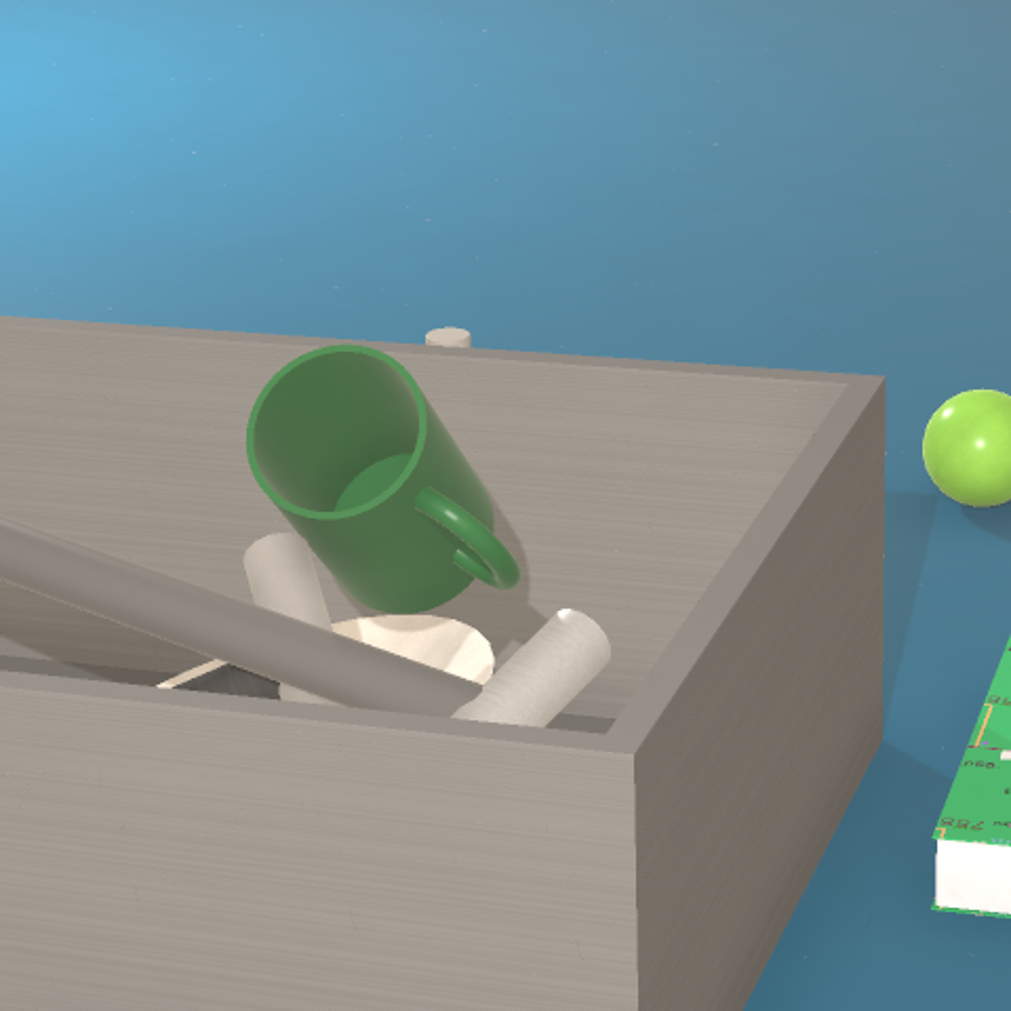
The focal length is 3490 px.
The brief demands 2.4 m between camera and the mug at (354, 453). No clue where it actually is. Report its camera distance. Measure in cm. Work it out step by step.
Physical size ~ 7.0 cm
Opposite edges: (304, 539), (454, 440)
Size in the image = sqrt((454 - 304)**2 + (539 - 440)**2) = 180 px
Depth = focal length * physical size / size in the image = 3490 * 7.0 / 180 = 135.7 cm
